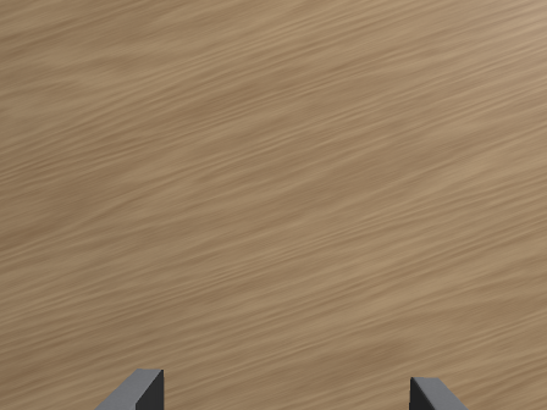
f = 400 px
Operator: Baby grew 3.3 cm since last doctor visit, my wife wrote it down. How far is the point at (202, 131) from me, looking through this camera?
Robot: About 16.2 cm.
